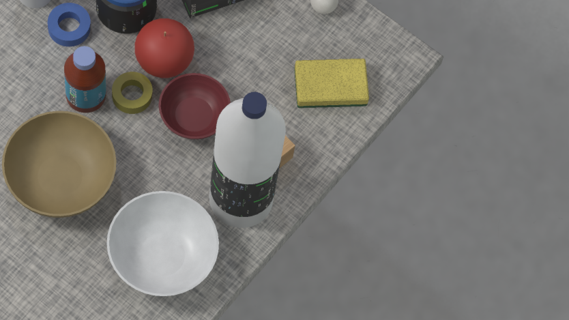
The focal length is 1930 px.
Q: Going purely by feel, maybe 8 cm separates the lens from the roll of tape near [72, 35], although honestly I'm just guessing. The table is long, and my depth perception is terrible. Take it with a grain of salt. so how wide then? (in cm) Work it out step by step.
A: Distance from the camera ≈ 275.1 cm
Edge pixels: (48, 24), (90, 24)
Span in pixels = 90 − 48 = 42 px
Physical span = distance from the camera × span in pixels ÷ focal length = 275.1 × 42 ÷ 1930 = 6.0 cm
